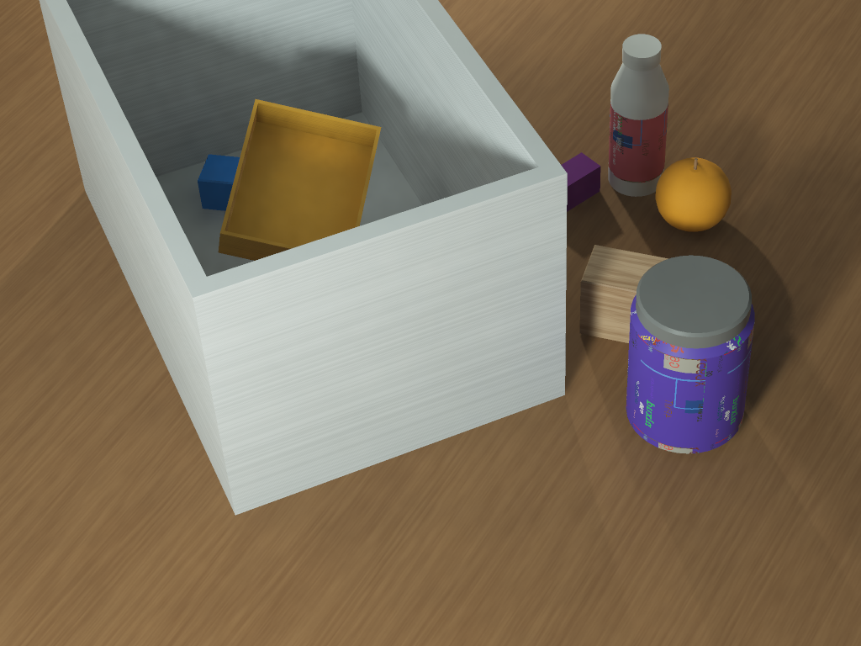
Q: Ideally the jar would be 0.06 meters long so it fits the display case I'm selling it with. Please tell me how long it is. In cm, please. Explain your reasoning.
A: Depth ≈ 131.6 cm
Edges: (686, 453), (695, 255)
Size in the image = √((695 − 686)² + (453 − 255)²) = 198 px
Focal length ≈ 1870 px
Actual size = depth × size in the image / focal length = 131.6 × 198 / 1870 = 13.9 cm
